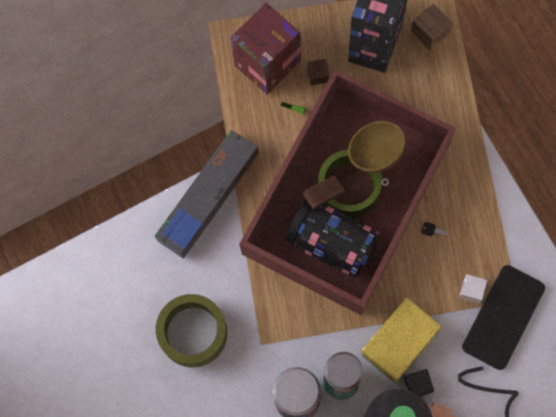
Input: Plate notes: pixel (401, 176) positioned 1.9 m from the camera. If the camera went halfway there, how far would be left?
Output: 0.95 m.
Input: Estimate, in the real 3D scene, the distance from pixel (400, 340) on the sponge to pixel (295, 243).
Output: 0.2 m.
